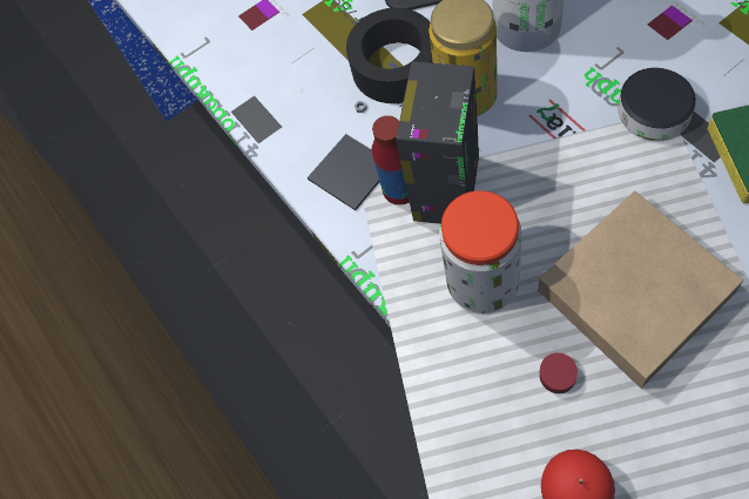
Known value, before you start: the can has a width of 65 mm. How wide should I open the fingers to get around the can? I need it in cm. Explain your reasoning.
Actual size ≈ 6.5 cm (as stated)
Answer: 6.5 cm
